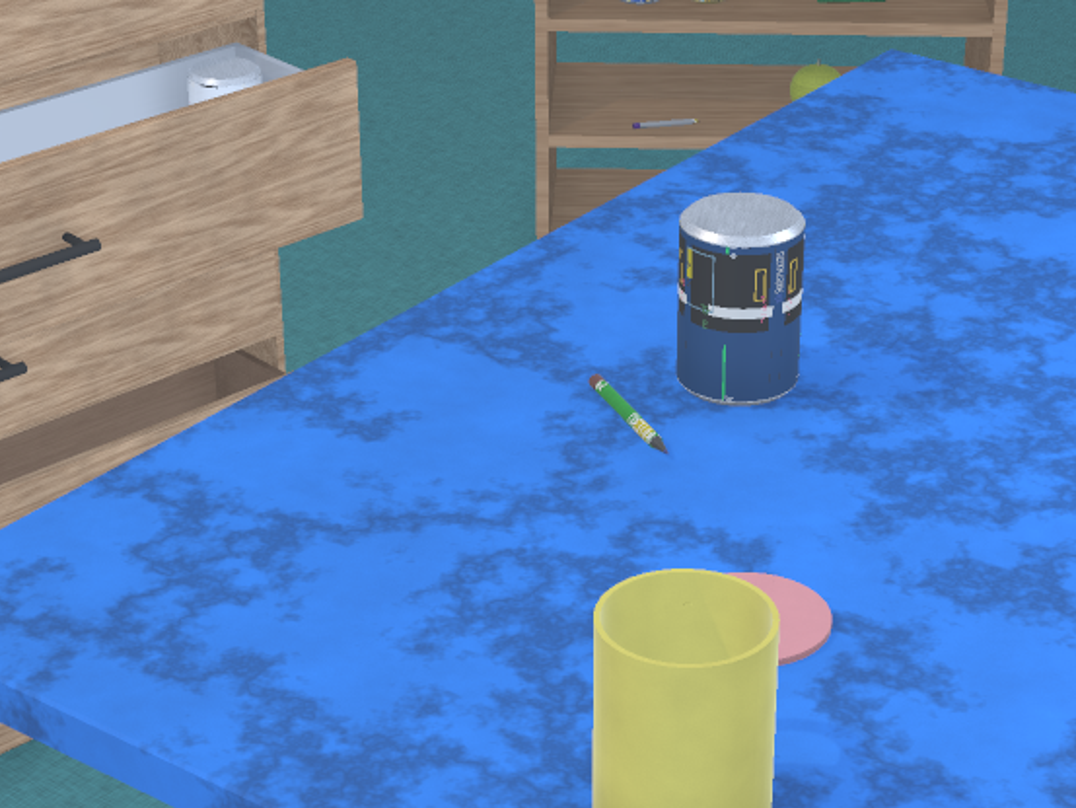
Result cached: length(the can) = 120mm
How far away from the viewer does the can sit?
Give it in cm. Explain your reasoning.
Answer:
Actual size = 12.0 cm, as given
Endpoints: (737, 403), (743, 193)
Size in the image = √((743 - 737)² + (403 - 193)²) = 210 px
Focal length ≈ 2650 px
Depth = focal length × actual size / size in the image = 2650 × 12.0 / 210 = 151.4 cm
